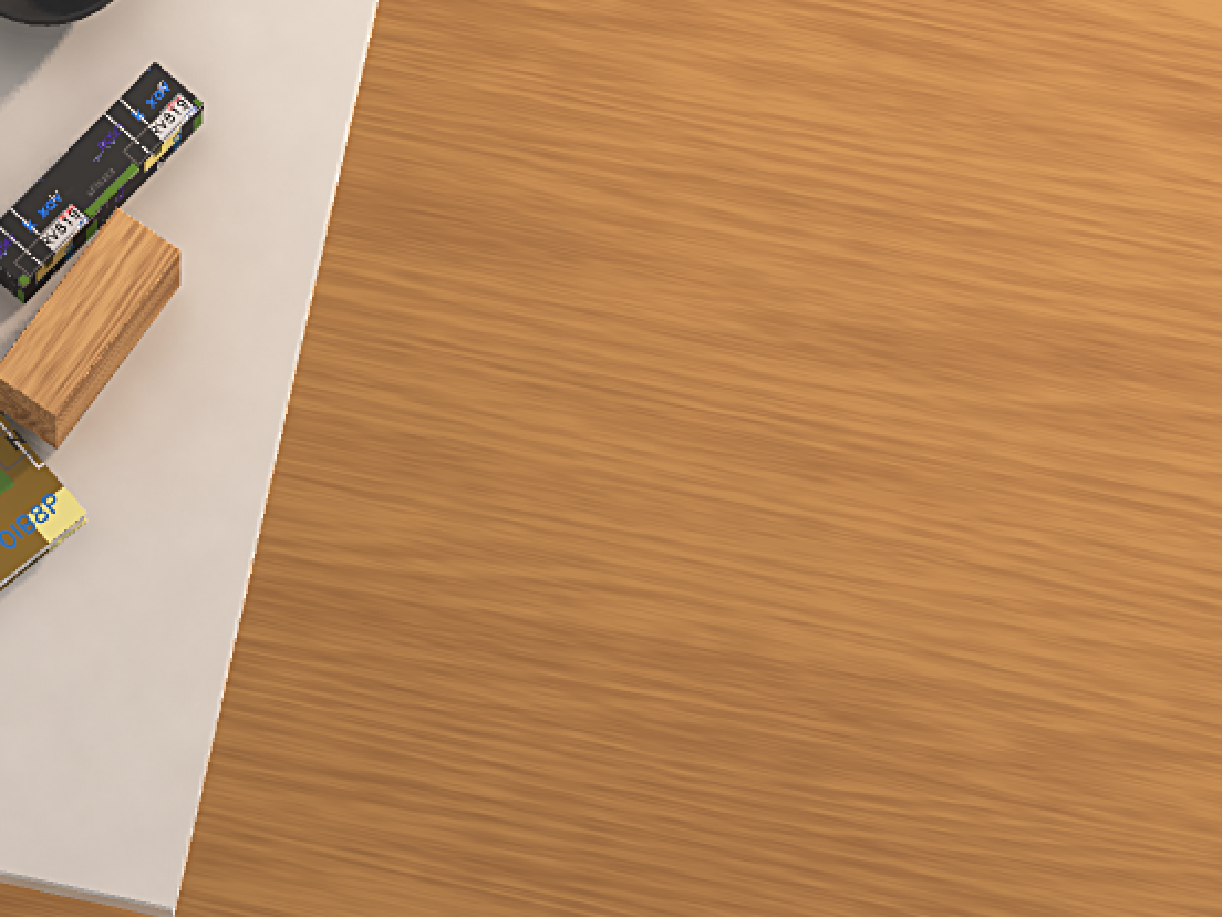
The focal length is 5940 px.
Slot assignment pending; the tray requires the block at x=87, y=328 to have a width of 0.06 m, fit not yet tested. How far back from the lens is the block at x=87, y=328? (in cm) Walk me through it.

Real size ~ 6.6 cm
Edges: (49, 299), (125, 357)
Size in the image = sqrt((125 - 49)**2 + (357 - 299)**2) = 96 px
Distance = focal length * real size / size in the image = 5940 * 6.6 / 96 = 408.4 cm
